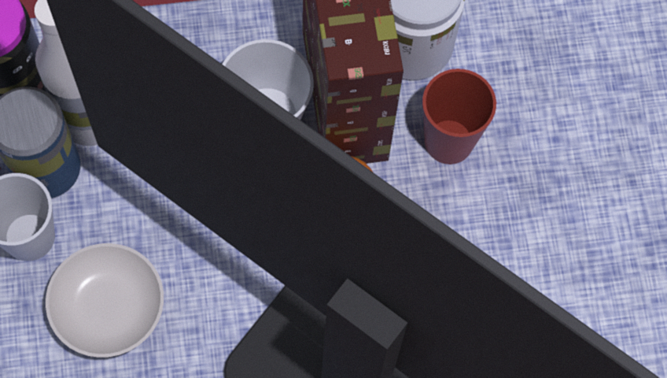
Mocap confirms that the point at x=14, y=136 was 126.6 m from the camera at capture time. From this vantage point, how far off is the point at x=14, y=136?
About 126.6cm, going by the photo. Is 126.6 m a typo?
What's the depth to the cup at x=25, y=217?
136.5cm.
